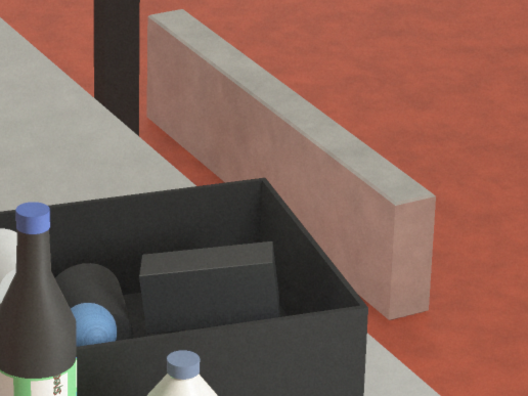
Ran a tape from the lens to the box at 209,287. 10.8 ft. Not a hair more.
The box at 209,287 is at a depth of 10.8 ft.
